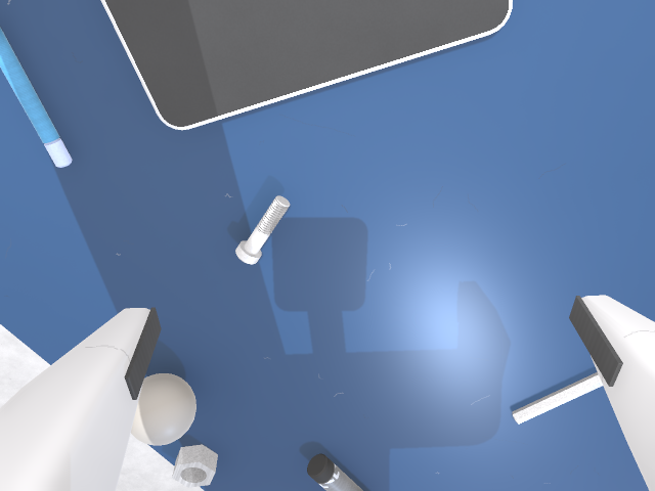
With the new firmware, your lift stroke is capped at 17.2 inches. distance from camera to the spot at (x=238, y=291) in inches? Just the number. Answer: 11.2
